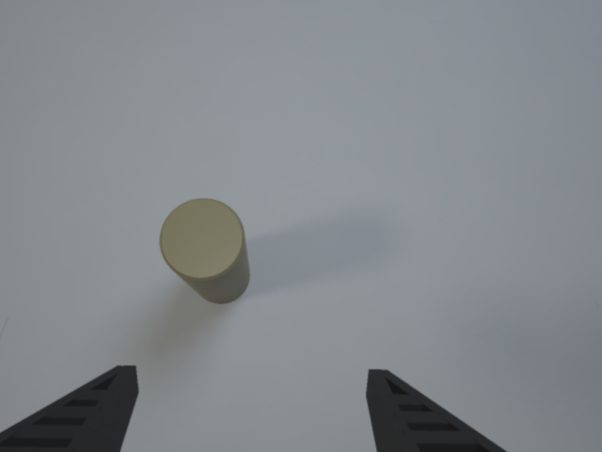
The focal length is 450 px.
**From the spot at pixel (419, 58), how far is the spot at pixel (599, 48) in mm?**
110 millimeters.

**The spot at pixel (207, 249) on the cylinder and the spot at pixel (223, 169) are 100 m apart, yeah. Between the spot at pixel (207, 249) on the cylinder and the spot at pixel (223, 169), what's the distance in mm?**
Roughly 100 millimeters. The 100 m figure must have the wrong number or unit.

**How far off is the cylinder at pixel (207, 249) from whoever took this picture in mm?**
149 millimeters.

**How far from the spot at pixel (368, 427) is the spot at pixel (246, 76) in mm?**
194 millimeters.

